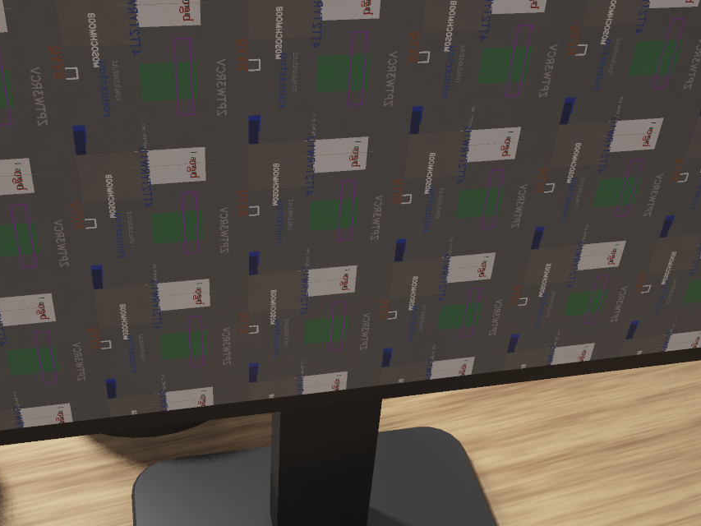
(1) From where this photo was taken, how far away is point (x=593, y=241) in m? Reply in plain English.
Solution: The depth is 0.452 metres.
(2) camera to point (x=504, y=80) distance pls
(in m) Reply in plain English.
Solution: About 0.385 metres from the camera.
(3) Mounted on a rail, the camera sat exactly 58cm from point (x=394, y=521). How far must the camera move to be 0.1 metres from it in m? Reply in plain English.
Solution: It works out to 0.48 metres.
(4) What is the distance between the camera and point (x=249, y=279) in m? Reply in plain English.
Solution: Depth: 0.418 metres.
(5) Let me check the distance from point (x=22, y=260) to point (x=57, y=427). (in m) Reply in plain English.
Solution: 0.101 metres
